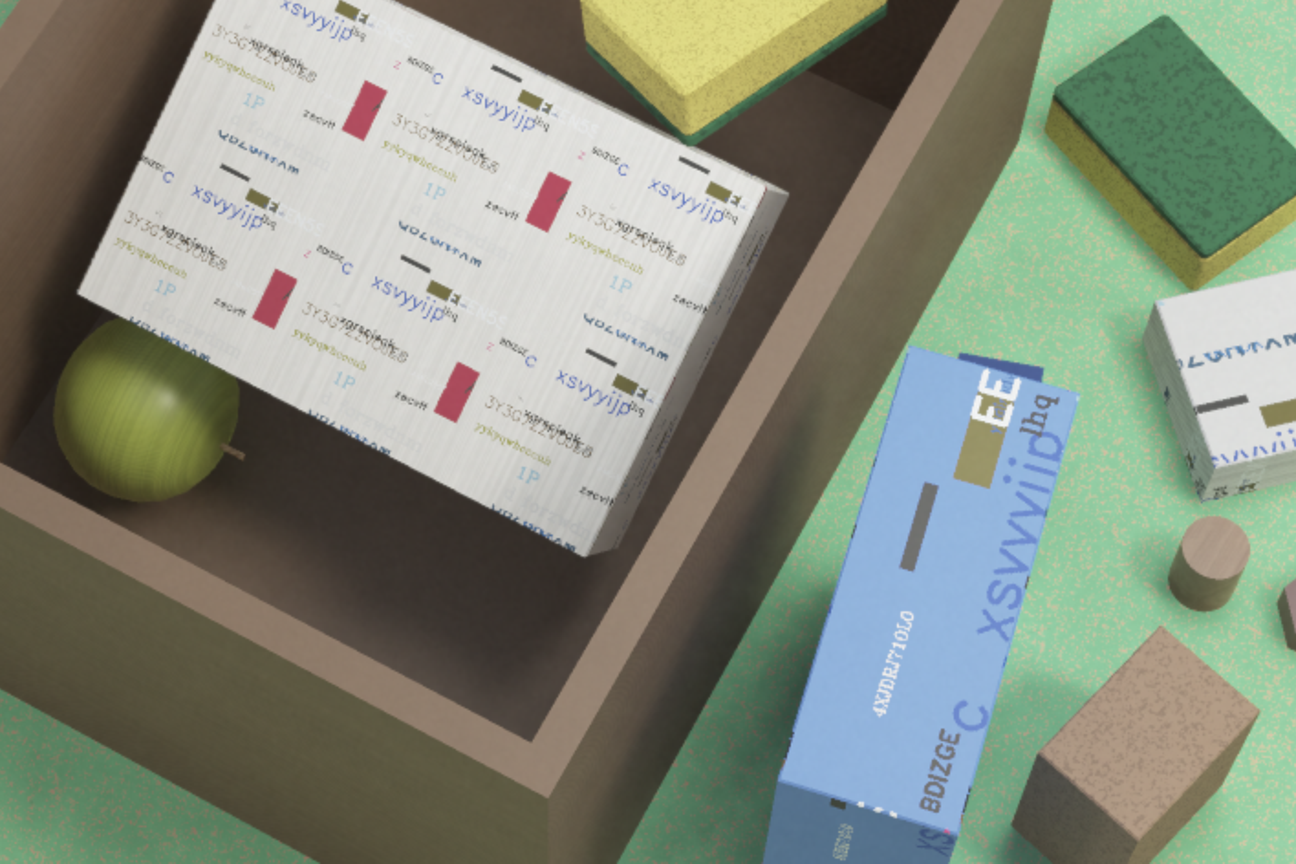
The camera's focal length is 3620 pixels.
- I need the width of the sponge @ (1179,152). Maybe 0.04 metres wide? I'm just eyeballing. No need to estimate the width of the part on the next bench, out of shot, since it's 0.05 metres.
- 0.07 metres
